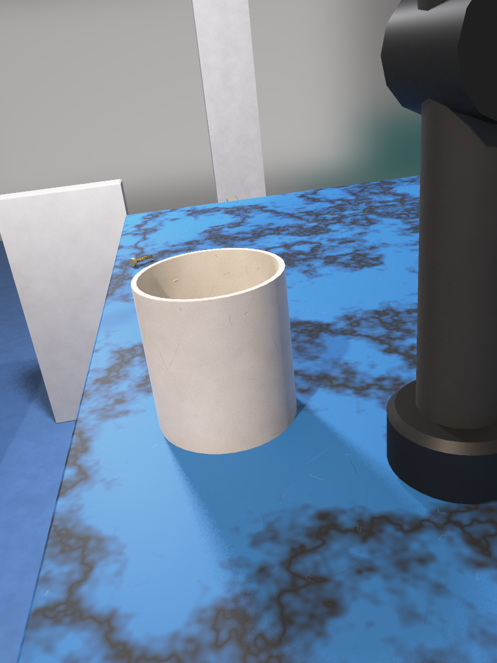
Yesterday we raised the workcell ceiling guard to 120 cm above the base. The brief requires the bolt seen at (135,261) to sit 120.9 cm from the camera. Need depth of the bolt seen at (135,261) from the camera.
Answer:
65.7 cm
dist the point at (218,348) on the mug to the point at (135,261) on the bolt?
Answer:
38.8 cm
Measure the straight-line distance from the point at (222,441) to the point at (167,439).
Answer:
3.9 cm
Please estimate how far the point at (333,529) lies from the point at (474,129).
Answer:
17.9 cm
